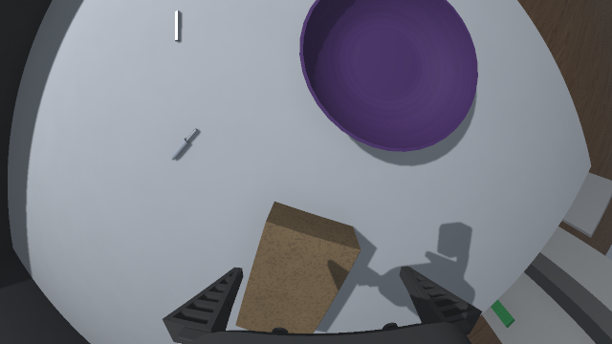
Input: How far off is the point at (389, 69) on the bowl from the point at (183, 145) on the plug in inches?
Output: 9.2
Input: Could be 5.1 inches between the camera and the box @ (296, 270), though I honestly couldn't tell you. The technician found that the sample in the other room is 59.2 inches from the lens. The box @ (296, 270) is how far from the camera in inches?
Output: 8.6
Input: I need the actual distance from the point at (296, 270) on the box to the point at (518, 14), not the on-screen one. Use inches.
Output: 17.5
